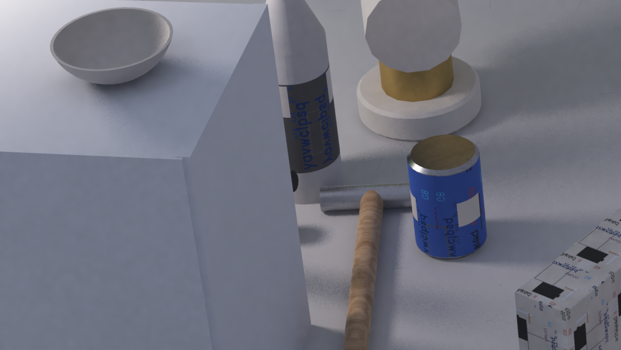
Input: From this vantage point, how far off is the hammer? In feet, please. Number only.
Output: 9.3
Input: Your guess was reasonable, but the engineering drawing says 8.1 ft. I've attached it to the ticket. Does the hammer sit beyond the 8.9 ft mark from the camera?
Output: nope
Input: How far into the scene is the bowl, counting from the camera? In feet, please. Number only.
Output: 7.2
